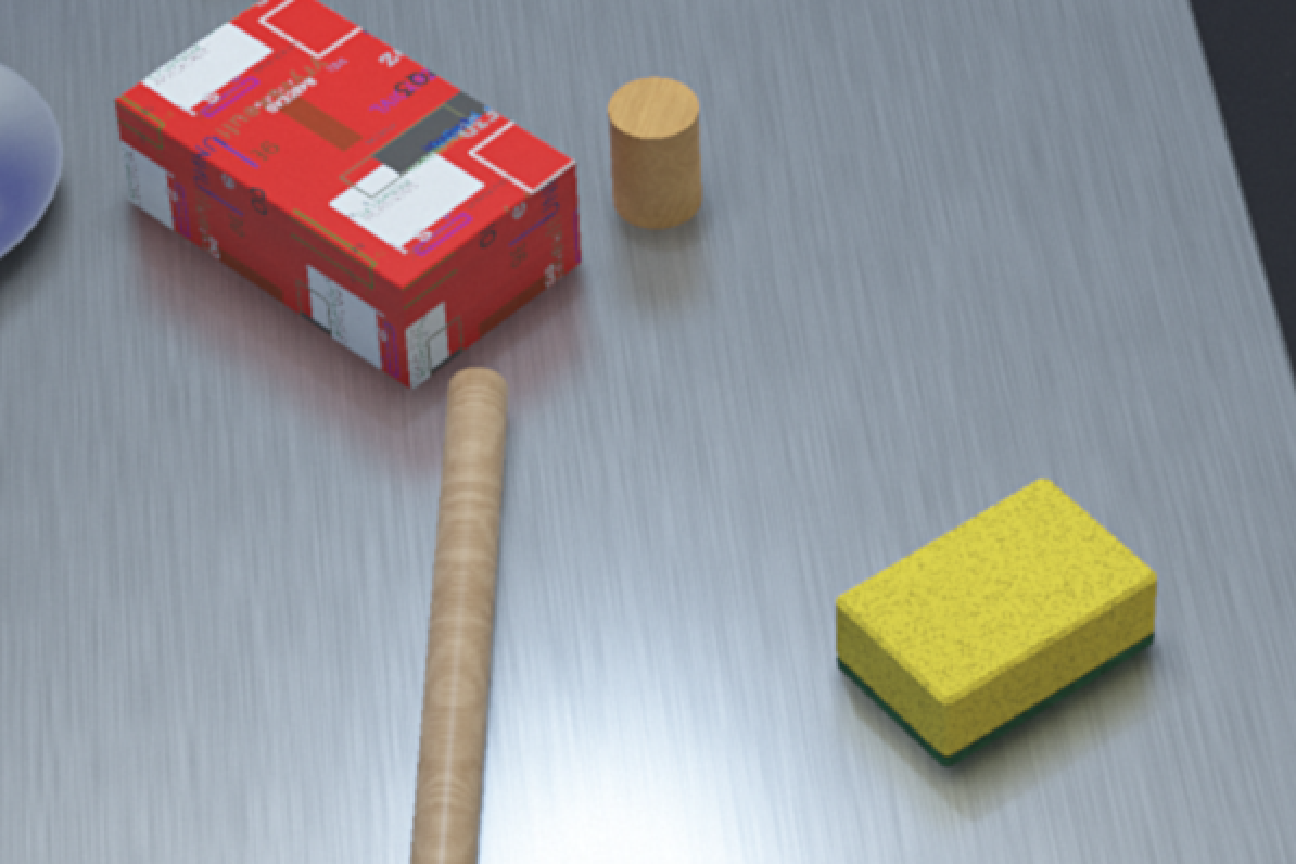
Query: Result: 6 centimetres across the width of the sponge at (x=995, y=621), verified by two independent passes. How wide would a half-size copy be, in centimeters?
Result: 3 centimetres
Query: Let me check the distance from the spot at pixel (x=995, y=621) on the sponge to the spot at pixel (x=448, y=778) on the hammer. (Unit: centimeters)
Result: around 17 centimetres
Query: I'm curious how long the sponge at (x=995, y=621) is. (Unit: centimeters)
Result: around 9 centimetres
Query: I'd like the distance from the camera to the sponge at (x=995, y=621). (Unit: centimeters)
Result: around 147 centimetres
